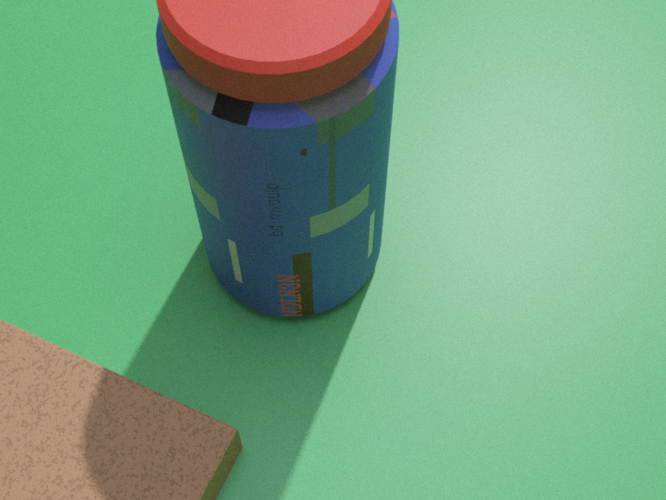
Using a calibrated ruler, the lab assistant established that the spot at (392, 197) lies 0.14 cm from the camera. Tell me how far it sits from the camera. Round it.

It looks closer to 37 cm, so I'd double-check that 0.14 cm.

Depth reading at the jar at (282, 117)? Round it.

24 cm

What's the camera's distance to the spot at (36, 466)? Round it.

30 cm

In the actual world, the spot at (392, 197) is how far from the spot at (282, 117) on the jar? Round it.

13 cm

